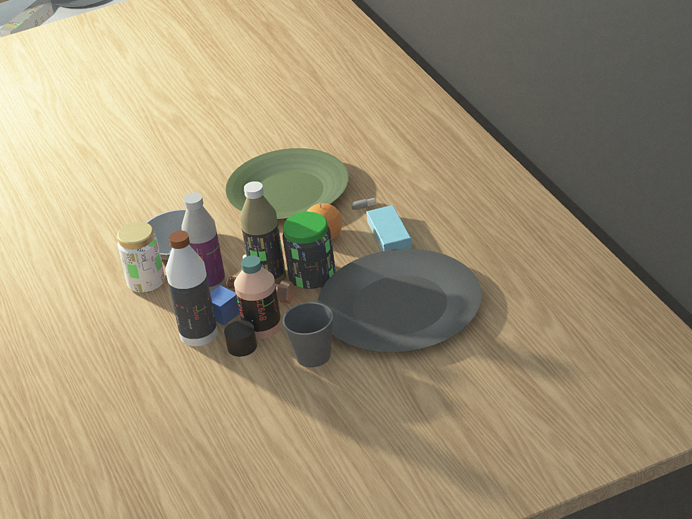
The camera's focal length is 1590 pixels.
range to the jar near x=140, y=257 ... 2.59 meters
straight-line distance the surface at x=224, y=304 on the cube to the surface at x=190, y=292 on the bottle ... 0.1 meters
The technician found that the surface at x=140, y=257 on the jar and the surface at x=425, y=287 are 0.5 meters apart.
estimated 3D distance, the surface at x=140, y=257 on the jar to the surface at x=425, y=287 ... 0.5 meters
